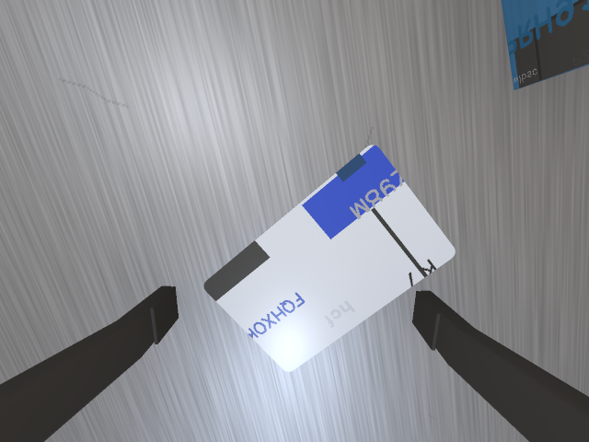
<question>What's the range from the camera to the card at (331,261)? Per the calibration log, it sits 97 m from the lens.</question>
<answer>97 m can't be right. It looks like about 97 mm.</answer>
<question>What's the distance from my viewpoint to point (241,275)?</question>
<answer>99 mm.</answer>
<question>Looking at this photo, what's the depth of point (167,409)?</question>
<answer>115 mm.</answer>
